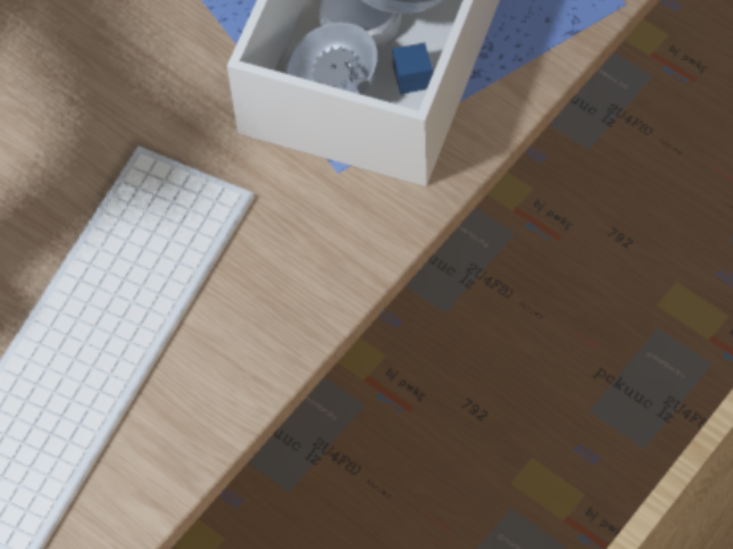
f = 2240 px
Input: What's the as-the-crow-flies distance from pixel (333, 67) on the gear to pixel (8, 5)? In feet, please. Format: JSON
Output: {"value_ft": 1.2}
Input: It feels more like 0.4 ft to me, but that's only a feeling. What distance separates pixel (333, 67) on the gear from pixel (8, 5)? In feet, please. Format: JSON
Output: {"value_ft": 1.2}
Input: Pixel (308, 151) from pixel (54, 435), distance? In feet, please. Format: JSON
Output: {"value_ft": 1.3}
